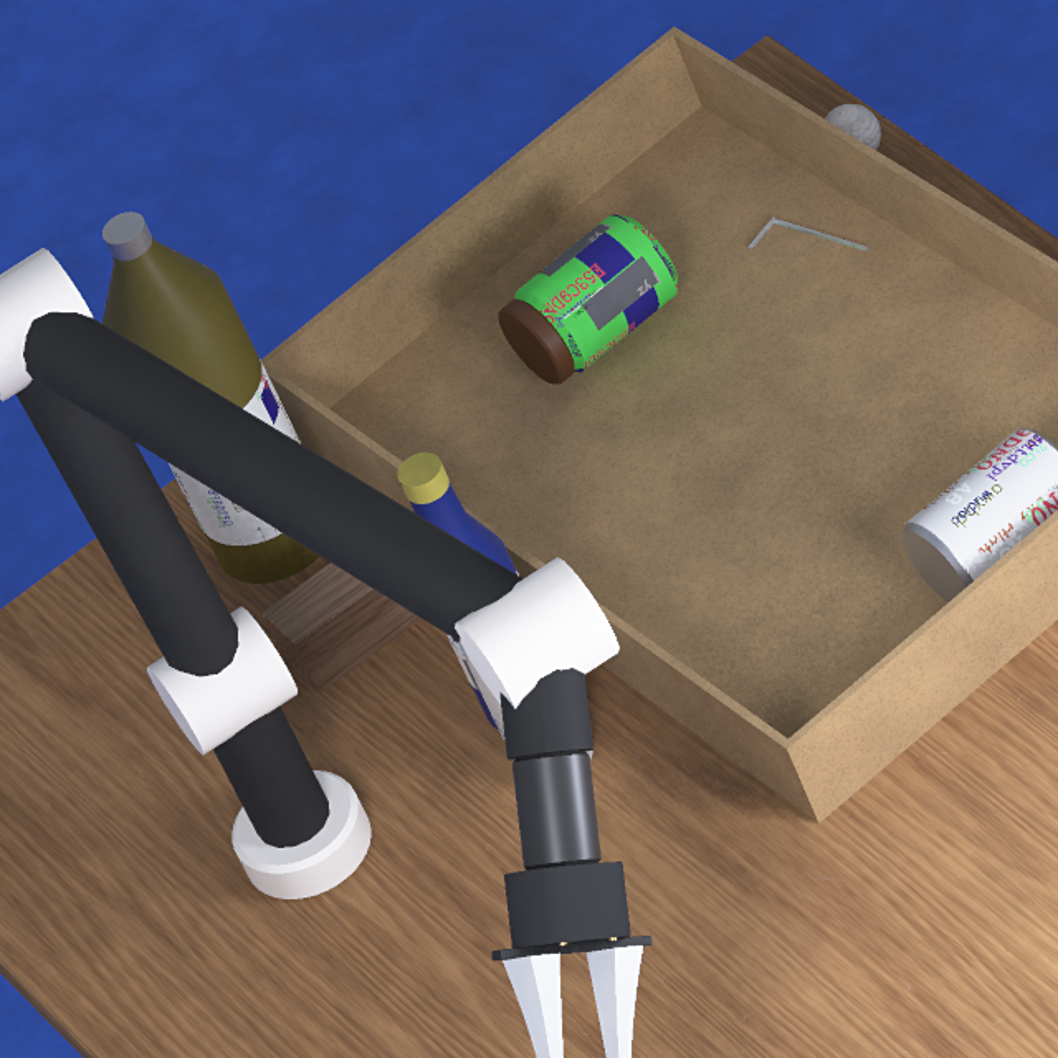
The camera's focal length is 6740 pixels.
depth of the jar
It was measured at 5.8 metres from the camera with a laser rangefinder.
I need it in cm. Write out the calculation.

Distance ≈ 580.0 cm (as stated)
There's nothing to calculate: the depth is 580.0 cm.
